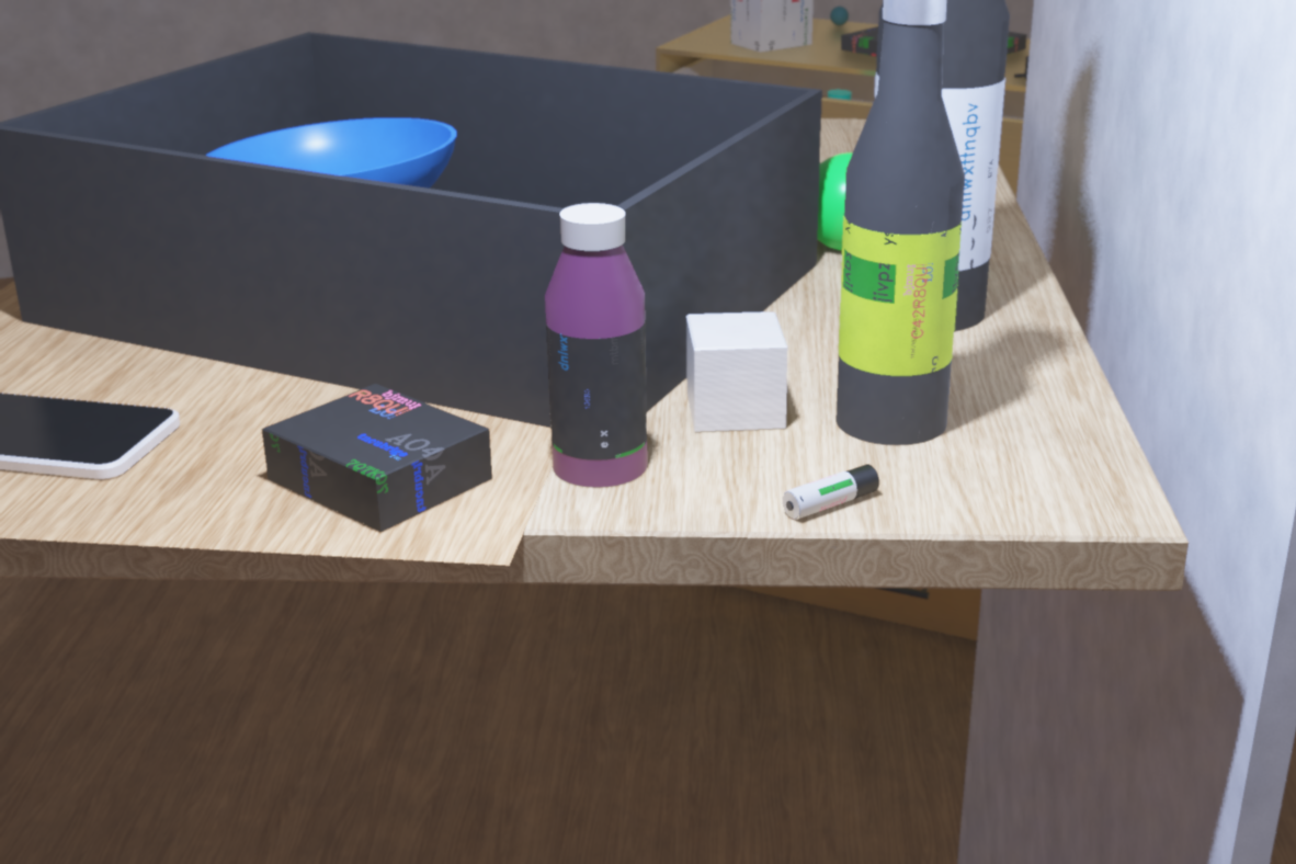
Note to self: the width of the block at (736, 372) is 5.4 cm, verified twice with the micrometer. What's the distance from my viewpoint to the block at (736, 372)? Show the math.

True span = 5.4 cm (as stated)
Opposite edges: (688, 373), (786, 370)
Apparent span = √((786 − 688)² + (373 − 370)²) = 98 px
Focal length ≈ 1590 px
Depth = focal length × true span ÷ apparent span = 1590 × 5.4 ÷ 98 = 87.6 cm
